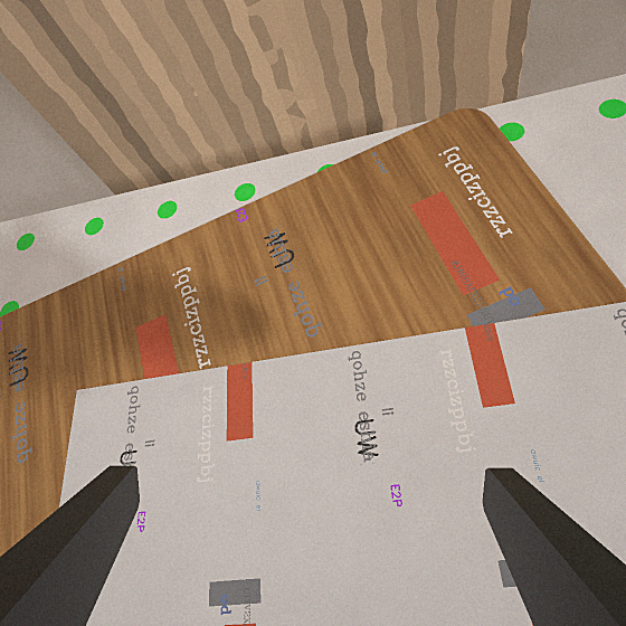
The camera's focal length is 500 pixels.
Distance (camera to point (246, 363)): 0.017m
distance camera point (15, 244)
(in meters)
Around 0.358m.

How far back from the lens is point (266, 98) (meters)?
Around 0.603m.

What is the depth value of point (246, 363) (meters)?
It looks closer to 0.27m, so I'd double-check that 0.017m.

